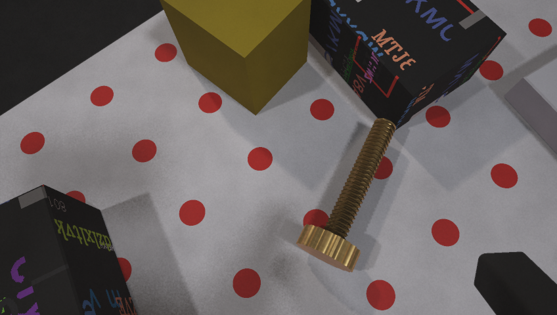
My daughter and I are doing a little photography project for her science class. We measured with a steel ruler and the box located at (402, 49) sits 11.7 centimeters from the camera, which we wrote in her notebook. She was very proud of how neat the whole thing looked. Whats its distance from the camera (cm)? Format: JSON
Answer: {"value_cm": 11.7}
